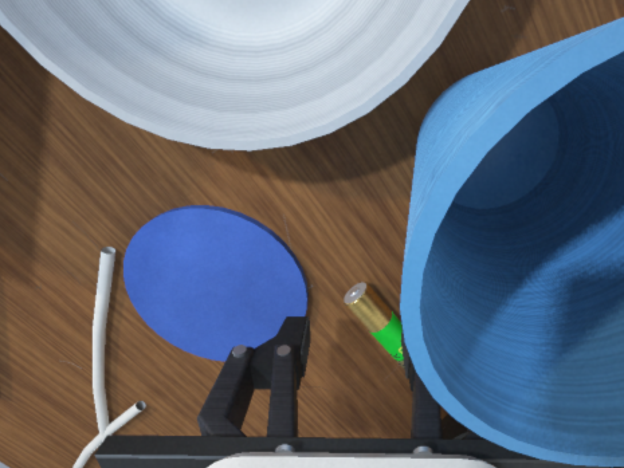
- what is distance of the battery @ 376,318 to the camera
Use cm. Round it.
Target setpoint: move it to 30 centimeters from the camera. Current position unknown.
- The distance from the camera to the battery @ 376,318 is 16 centimeters.
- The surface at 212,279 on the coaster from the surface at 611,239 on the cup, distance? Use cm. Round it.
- The Euclidean distance from the surface at 212,279 on the coaster to the surface at 611,239 on the cup measures 16 centimeters.
